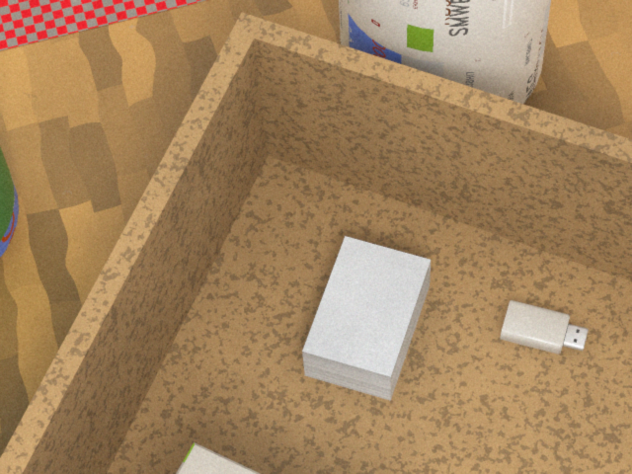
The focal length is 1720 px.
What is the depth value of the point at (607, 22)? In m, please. Approximately 0.643 meters.
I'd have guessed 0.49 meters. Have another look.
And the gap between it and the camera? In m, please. Approximately 0.643 meters.
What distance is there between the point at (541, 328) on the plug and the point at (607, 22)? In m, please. Approximately 0.136 meters.
